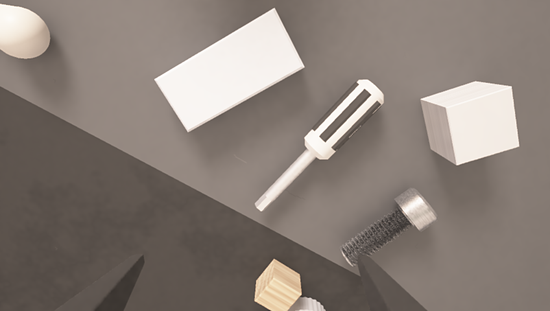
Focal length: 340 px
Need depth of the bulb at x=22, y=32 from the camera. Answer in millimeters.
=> approximately 169 mm
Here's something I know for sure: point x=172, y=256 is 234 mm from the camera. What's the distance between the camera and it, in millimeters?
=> 234 mm
